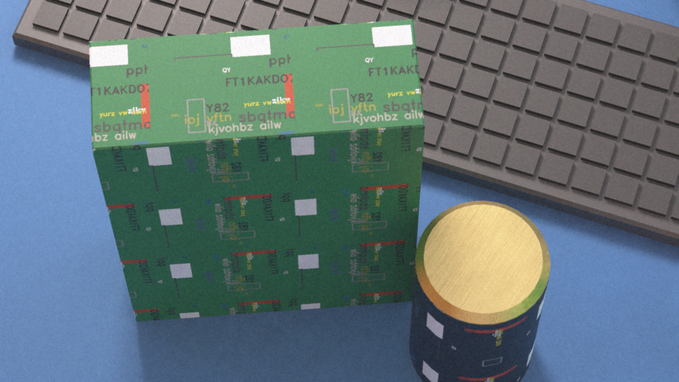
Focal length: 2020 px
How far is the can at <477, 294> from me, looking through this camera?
97.4 cm.
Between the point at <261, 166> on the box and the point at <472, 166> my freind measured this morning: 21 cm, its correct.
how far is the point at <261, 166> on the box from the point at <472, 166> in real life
21 cm.
